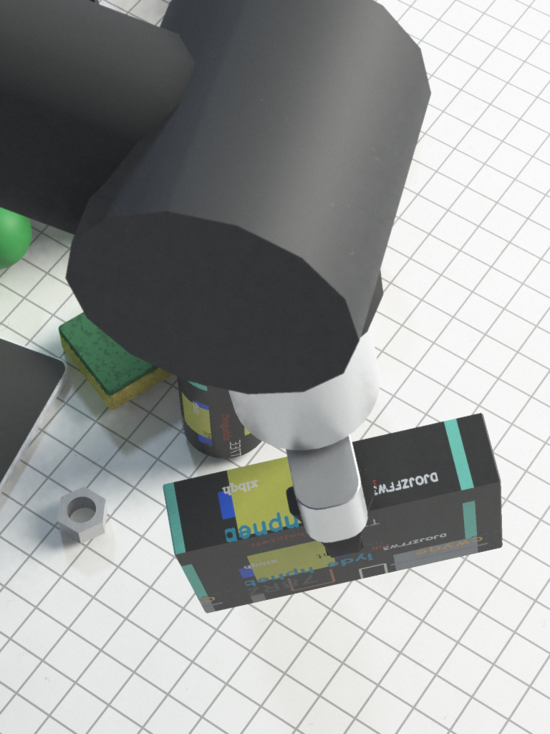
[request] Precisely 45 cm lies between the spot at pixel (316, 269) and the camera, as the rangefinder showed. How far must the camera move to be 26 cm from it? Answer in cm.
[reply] 19 cm
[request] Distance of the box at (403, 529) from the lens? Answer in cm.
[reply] Roughly 65.6 cm
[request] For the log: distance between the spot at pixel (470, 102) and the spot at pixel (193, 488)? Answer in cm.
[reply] Roughly 53.1 cm
